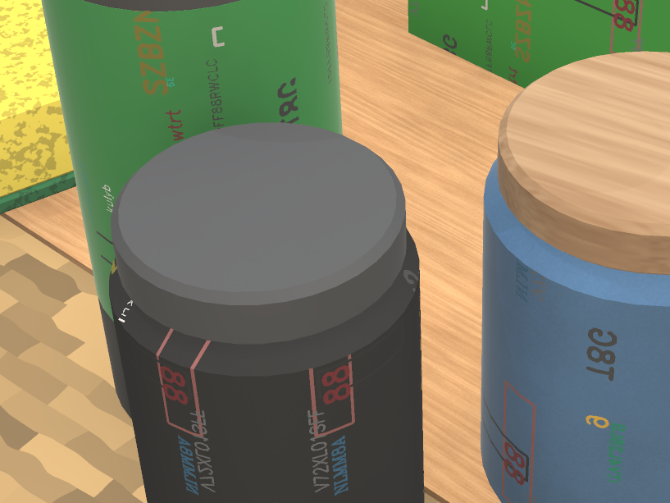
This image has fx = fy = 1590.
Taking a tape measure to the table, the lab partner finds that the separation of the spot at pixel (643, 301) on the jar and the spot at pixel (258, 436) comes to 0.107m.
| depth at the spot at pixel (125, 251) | 0.4m |
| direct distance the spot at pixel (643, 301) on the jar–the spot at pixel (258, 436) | 0.107m |
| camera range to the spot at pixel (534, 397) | 0.46m |
